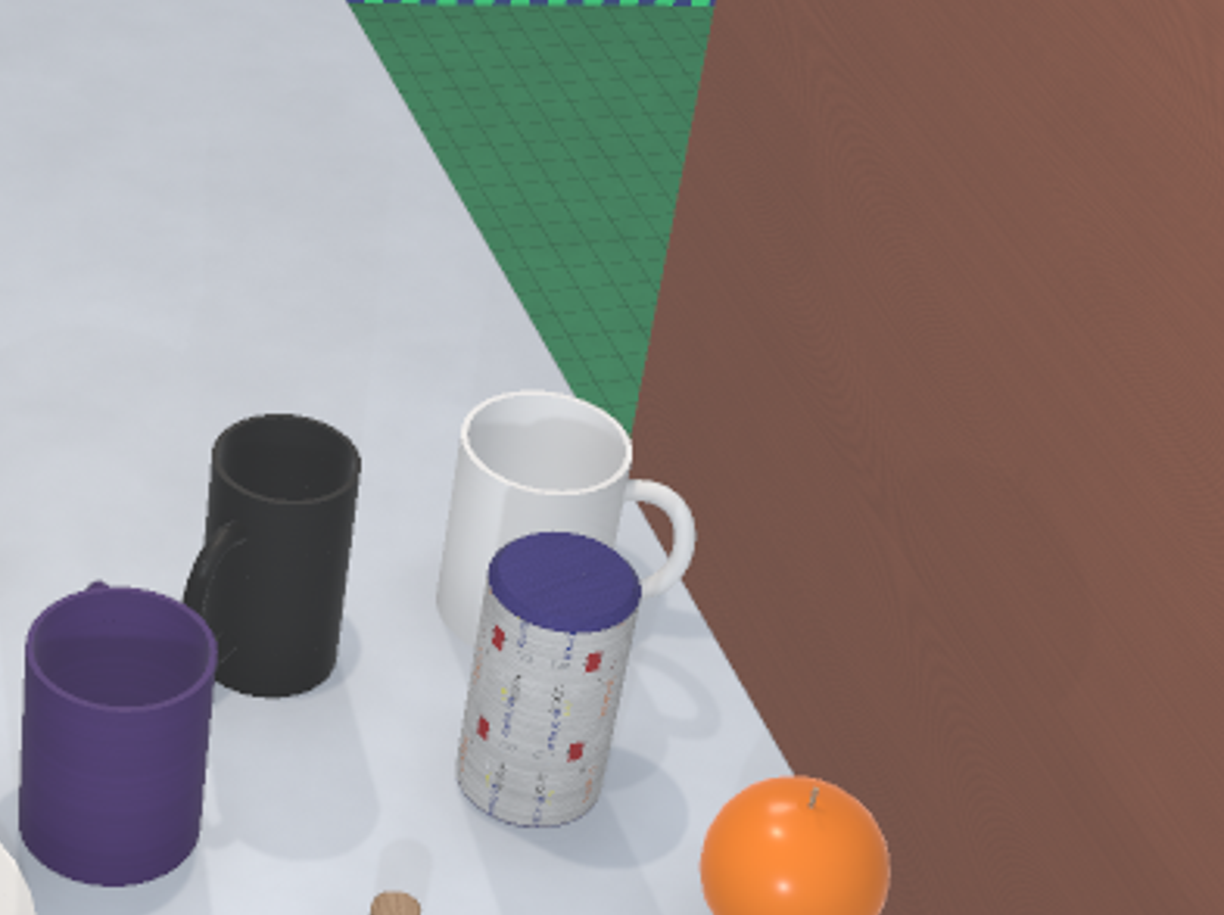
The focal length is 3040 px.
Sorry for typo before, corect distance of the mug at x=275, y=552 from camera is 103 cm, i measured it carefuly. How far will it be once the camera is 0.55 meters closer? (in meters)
That would be 0.48 meters.

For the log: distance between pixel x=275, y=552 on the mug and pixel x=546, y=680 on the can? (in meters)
0.11 meters

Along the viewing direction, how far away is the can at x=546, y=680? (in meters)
The camera is 0.99 meters from the can at x=546, y=680.

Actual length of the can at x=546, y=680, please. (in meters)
0.1 meters.

